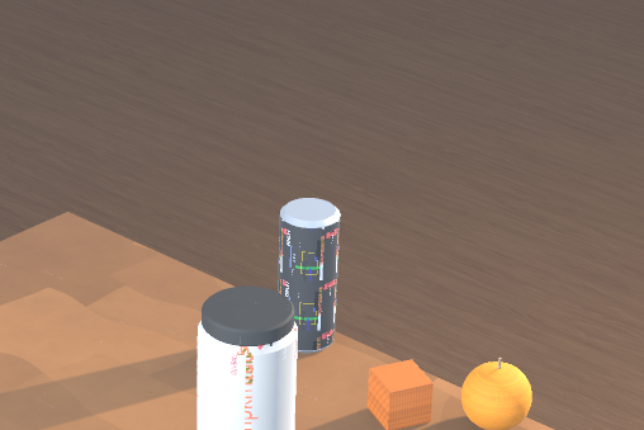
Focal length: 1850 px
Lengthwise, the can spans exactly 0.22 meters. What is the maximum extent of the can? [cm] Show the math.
Real size: about 22.0 cm (as stated)
No estimate is needed, so the answer is 22.0 cm.
